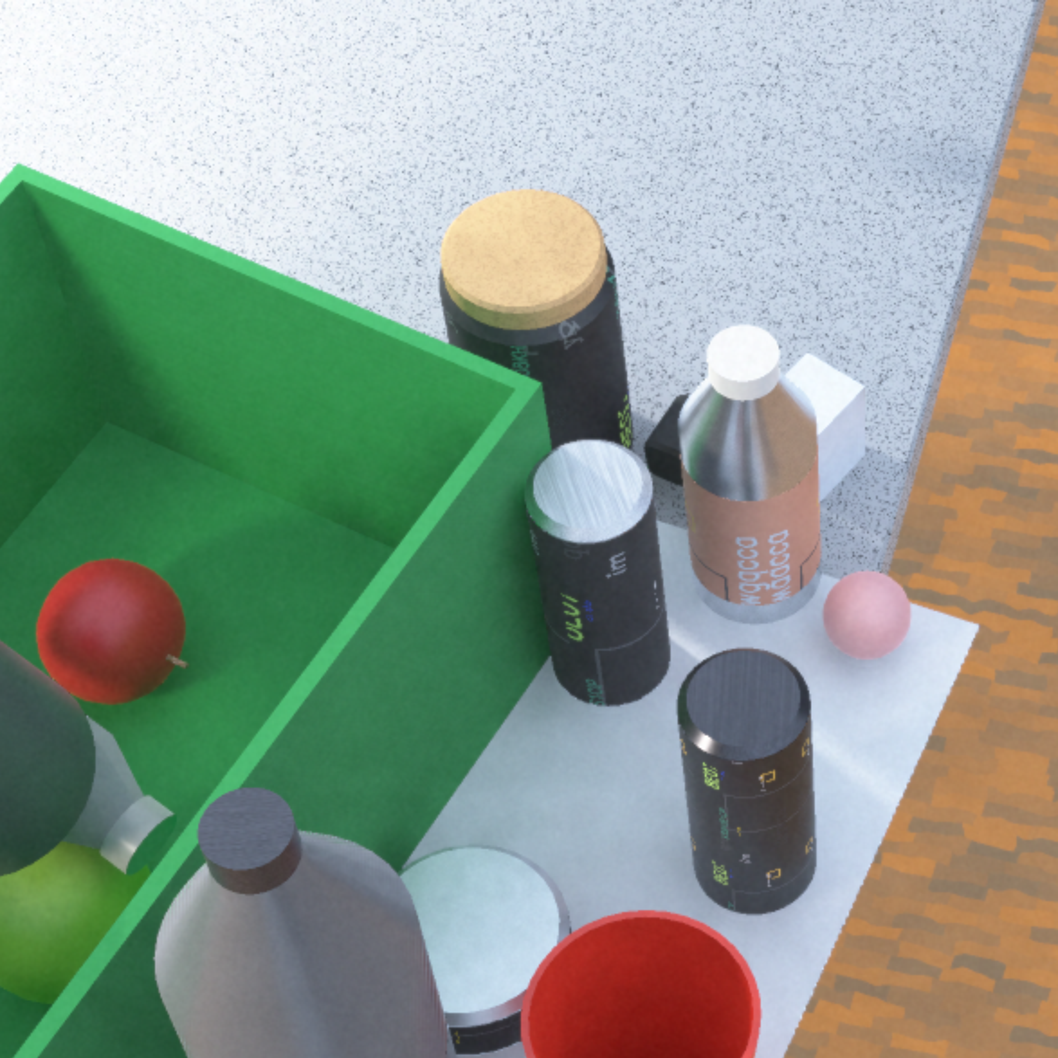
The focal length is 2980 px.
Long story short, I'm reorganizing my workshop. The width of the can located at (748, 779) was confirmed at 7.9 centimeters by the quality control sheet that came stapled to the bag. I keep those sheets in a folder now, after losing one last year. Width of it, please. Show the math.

Physical span ≈ 7.9 cm (given)
Answer: 7.9 cm
